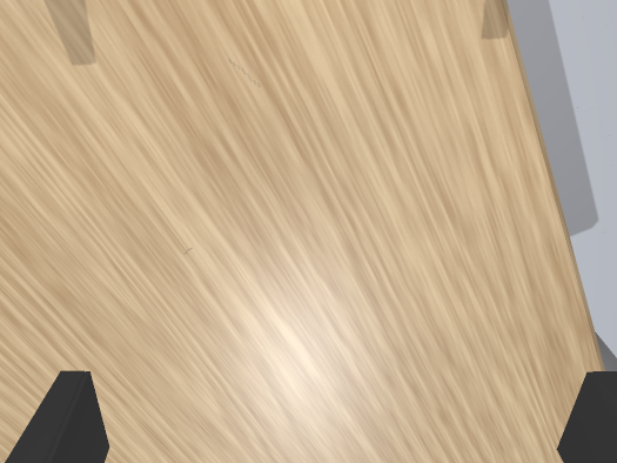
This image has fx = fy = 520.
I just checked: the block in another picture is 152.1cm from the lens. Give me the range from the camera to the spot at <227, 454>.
The distance between the lens and the spot at <227, 454> is 21.3cm.
